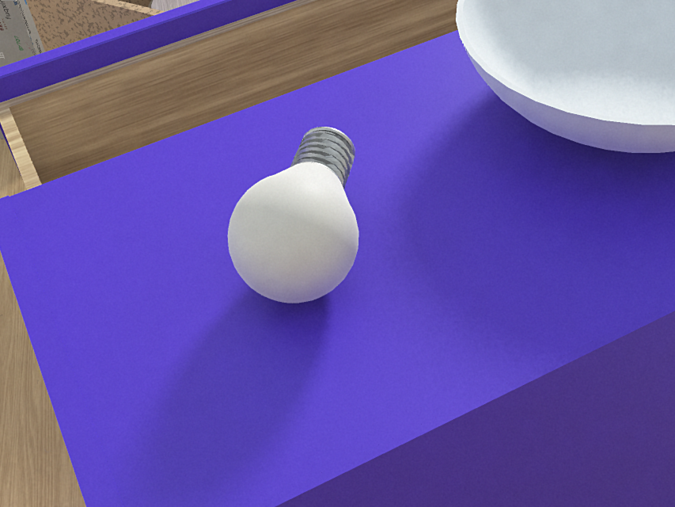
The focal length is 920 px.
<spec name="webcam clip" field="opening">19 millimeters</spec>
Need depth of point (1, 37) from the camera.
930 millimeters
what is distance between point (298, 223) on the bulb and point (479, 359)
88 millimeters
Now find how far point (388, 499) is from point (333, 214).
113 millimeters
